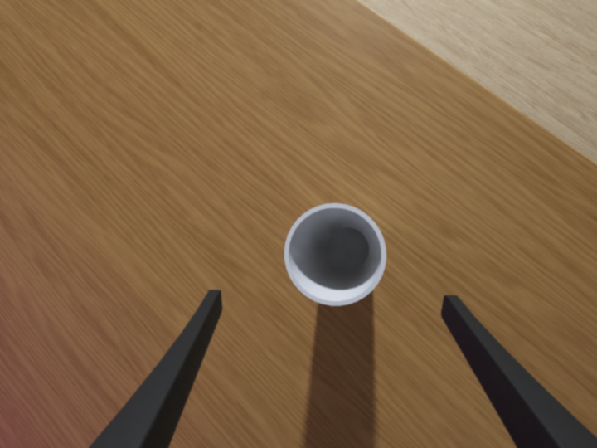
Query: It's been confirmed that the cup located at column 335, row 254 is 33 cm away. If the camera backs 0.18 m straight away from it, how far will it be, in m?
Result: 0.51
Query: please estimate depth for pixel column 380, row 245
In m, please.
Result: 0.218
